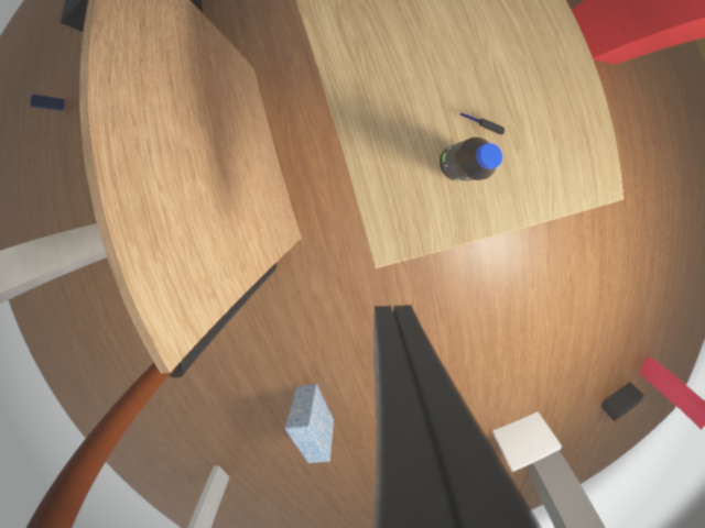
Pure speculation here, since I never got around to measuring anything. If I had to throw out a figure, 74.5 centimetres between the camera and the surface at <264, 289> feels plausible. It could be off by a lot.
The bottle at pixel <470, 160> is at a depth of 29.7 centimetres.
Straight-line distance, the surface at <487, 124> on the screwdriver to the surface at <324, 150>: 85.3 centimetres.
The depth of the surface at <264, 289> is 126.9 centimetres.
